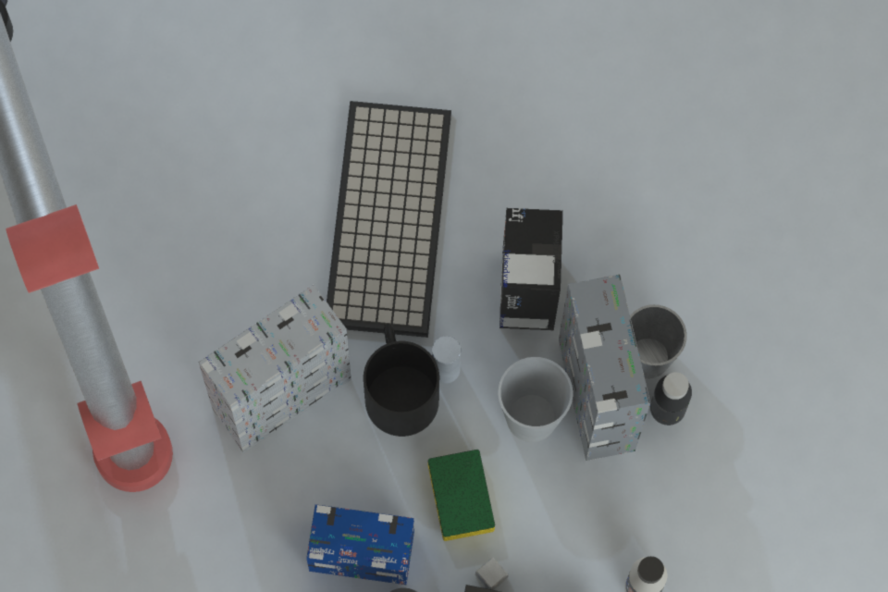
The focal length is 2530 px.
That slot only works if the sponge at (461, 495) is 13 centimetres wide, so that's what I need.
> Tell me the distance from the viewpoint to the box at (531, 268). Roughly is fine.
300 centimetres
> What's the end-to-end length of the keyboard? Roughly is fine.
30 centimetres
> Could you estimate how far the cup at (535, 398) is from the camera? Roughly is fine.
312 centimetres
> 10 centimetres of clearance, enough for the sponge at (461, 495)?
yes
